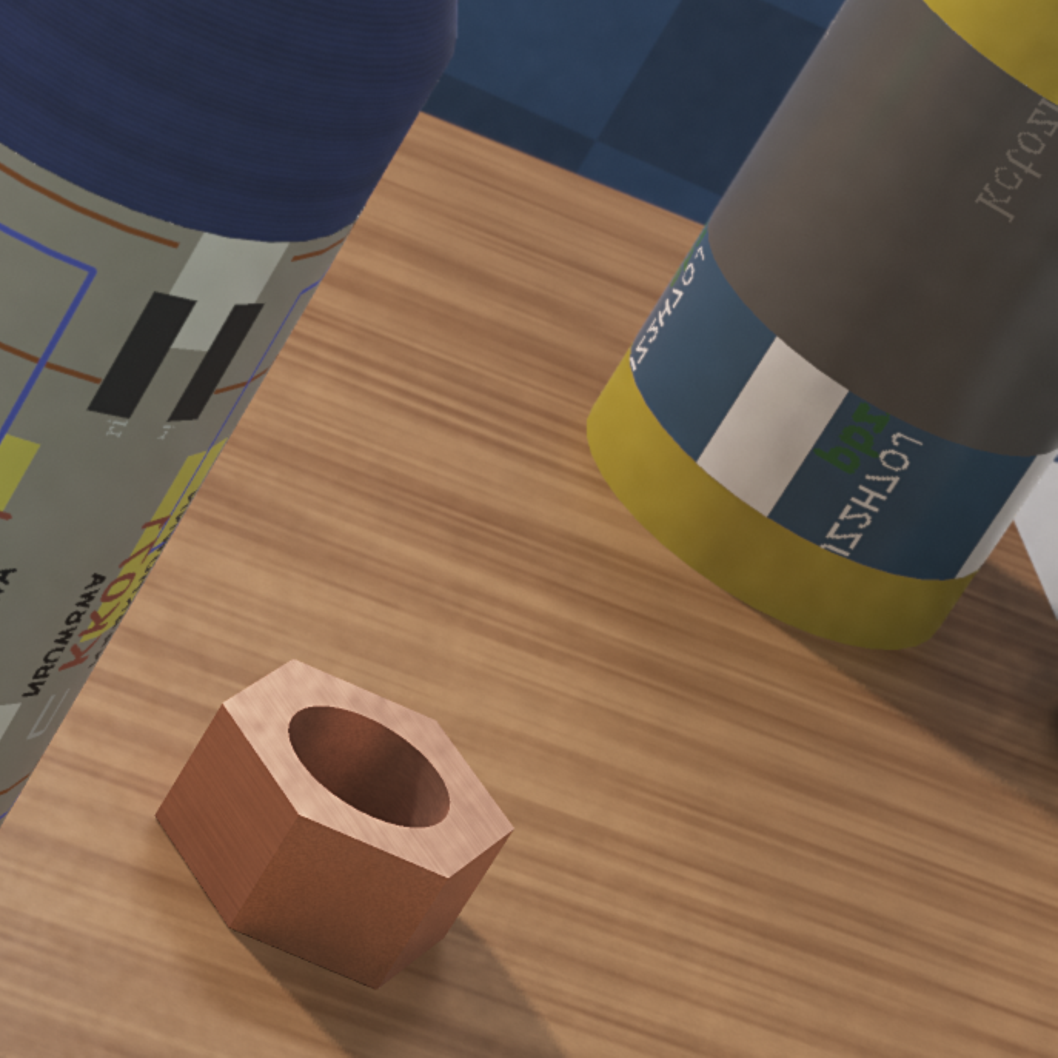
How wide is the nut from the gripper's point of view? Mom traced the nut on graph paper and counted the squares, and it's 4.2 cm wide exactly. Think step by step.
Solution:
Real size ≈ 4.2 cm (from the question)
There's nothing to calculate: the width is 4.2 cm.
